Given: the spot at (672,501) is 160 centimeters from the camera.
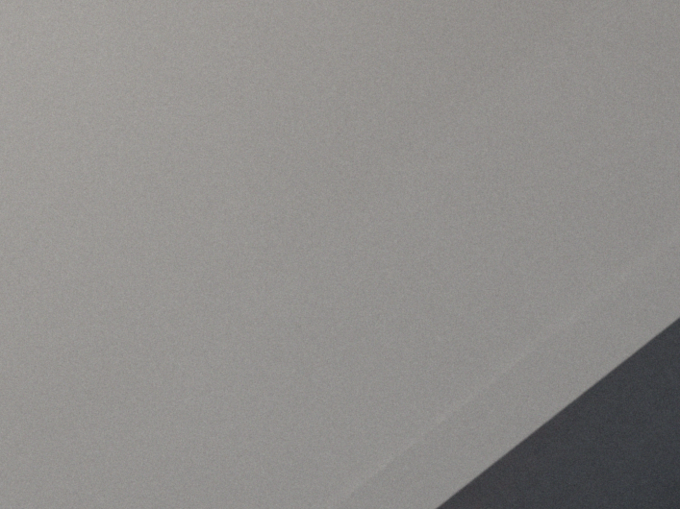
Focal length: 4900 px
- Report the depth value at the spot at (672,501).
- The depth is 160 centimeters.
